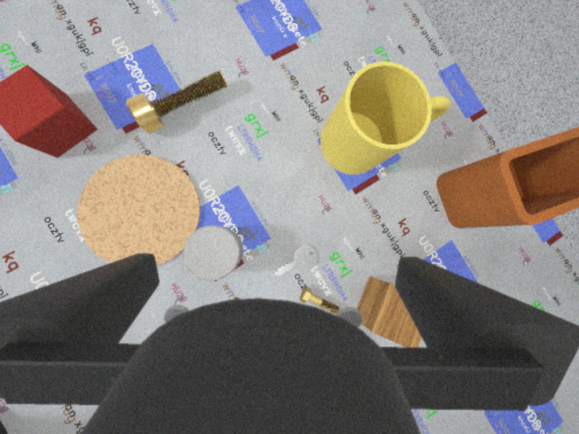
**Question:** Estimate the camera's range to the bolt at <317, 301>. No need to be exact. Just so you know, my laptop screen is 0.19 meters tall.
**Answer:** The depth is 0.23 meters.

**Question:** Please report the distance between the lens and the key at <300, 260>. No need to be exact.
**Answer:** 0.24 meters, roughly.

